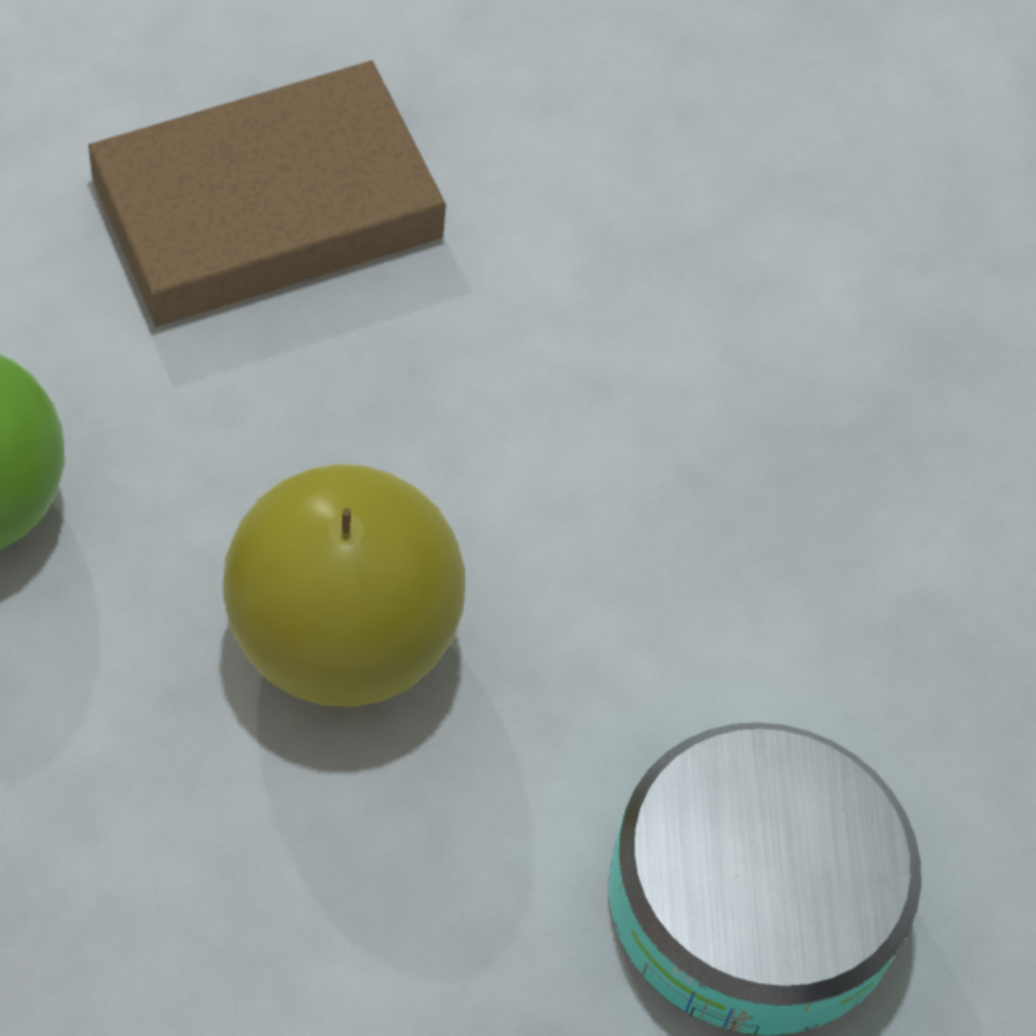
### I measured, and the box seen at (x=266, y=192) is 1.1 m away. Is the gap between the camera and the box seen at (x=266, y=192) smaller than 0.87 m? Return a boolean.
false

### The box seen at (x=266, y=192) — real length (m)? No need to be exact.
0.14

